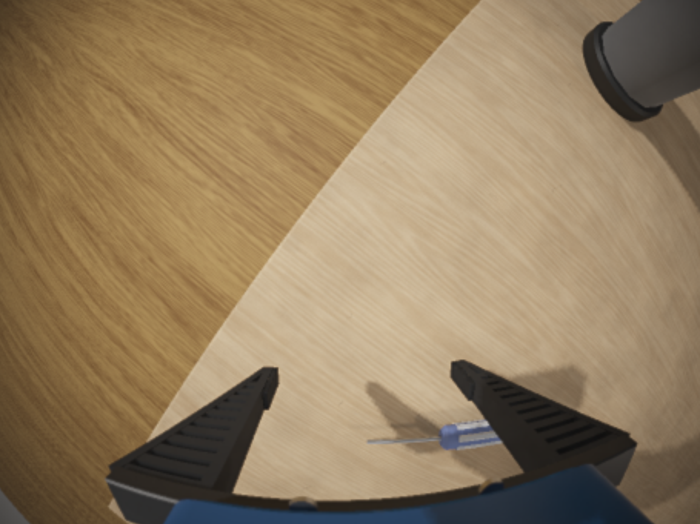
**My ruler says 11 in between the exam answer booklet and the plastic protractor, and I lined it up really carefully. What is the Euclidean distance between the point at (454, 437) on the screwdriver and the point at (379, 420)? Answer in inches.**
Measured point to point, the point at (454, 437) on the screwdriver and the point at (379, 420) are 2 in apart.

